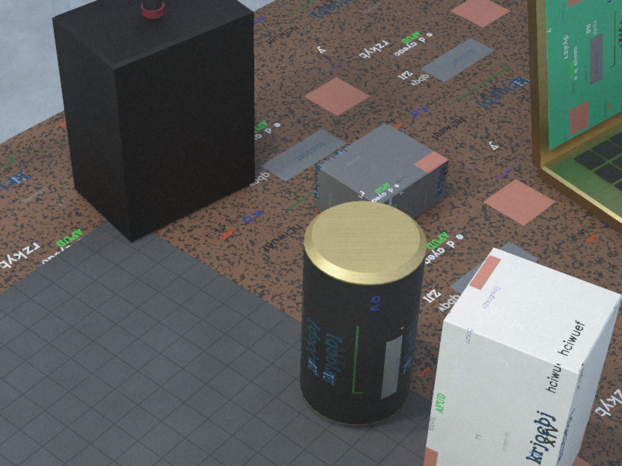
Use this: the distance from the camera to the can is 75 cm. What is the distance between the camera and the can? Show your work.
Distance = 75.0 cm (from the question)
So the depth is 75.0 cm.
